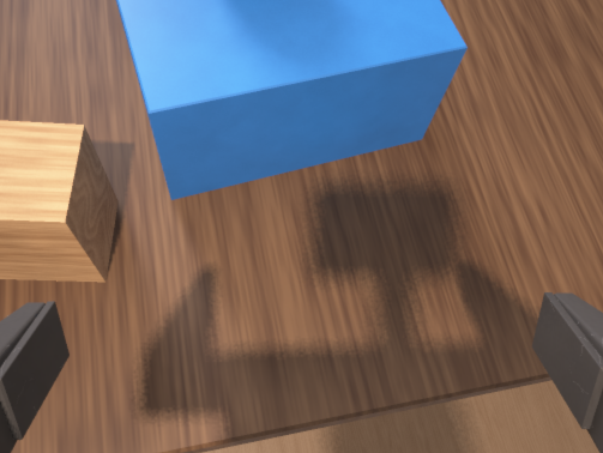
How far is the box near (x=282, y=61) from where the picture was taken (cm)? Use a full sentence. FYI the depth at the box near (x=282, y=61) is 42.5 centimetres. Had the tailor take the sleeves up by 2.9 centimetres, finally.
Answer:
The z-distance from the camera to the box near (x=282, y=61) is 42.5 centimetres.
